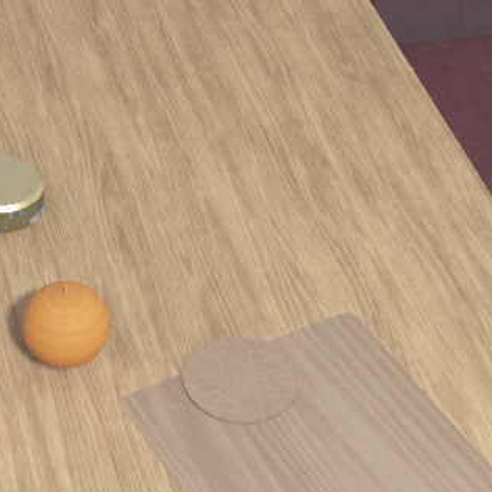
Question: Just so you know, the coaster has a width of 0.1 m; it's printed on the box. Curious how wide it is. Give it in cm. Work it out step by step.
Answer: Real span = 10.0 cm (from the question)
Answer: 10.0 cm
